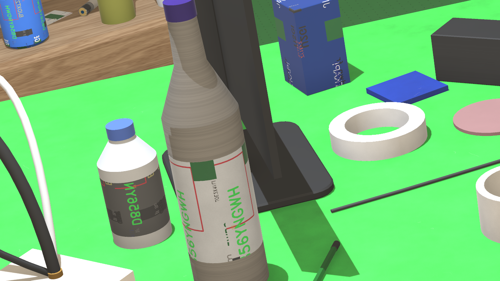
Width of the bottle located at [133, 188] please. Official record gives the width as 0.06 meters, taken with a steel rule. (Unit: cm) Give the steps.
True size = 6.0 cm (as stated)
No estimate is needed, so the answer is 6.0 cm.
